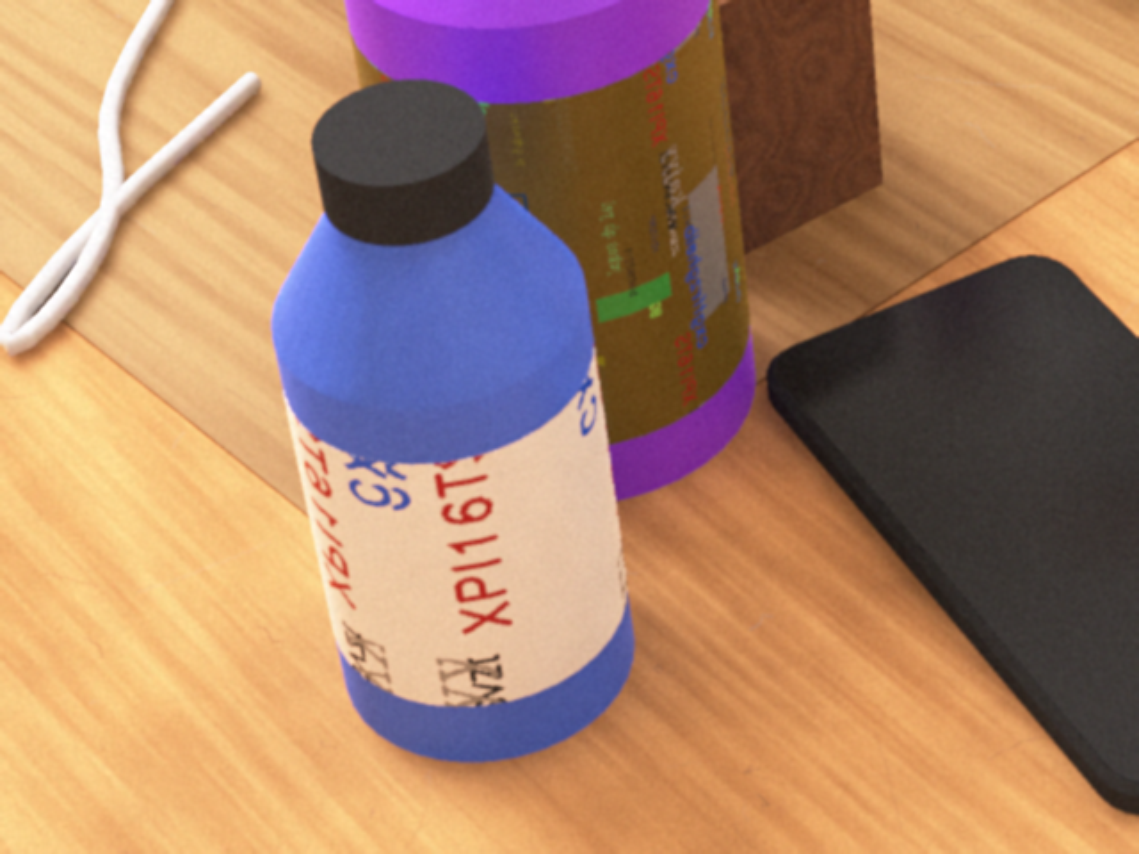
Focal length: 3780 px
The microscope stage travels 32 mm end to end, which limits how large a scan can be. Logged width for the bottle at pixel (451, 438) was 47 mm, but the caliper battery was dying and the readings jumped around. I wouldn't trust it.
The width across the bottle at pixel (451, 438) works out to 55 mm.
